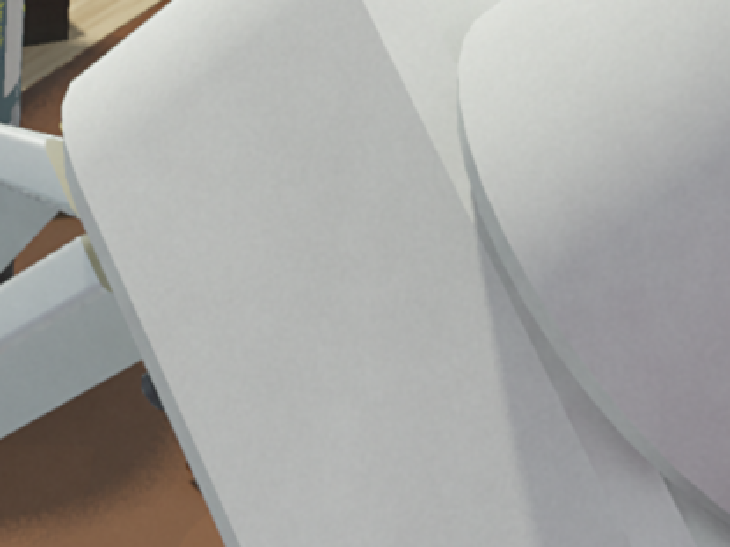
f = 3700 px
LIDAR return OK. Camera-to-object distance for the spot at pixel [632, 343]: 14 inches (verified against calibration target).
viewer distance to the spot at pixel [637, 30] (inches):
14
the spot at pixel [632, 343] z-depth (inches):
14
